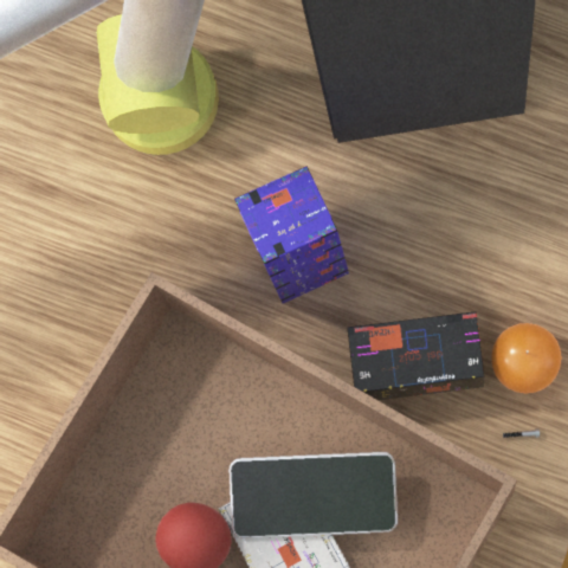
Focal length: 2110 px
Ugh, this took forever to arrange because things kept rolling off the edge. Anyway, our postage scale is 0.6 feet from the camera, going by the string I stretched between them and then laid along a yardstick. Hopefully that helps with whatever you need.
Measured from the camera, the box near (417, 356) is 6.7 feet away.
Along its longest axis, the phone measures 0.5 feet.
